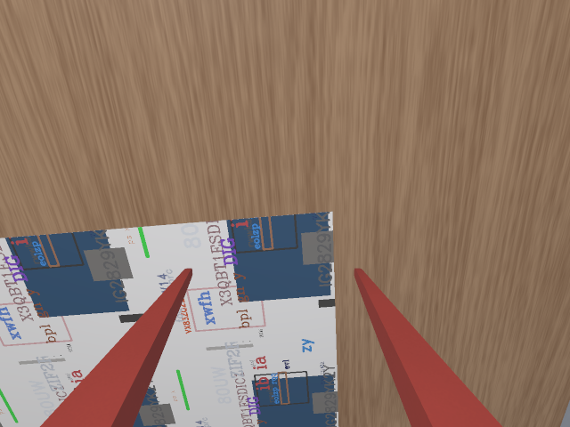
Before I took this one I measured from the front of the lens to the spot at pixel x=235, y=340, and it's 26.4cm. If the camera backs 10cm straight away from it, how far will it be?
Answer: 36.4cm.
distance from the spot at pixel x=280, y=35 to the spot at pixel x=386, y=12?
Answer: Approximately 6cm.
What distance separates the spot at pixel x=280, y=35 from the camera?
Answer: Approximately 18.5cm.
